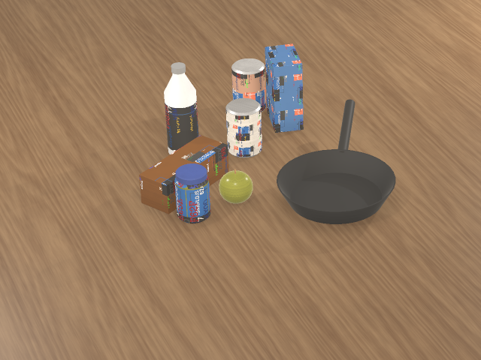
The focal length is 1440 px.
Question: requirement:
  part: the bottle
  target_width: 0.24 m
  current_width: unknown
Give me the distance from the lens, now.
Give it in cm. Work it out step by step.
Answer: True size ≈ 6.5 cm
Endpoints: (165, 108), (196, 106)
Apparent size = √((196 - 165)² + (108 - 106)²) = 31 px
Distance from the camera = focal length · true size / apparent size = 1440 · 6.5 / 31 = 301.9 cm
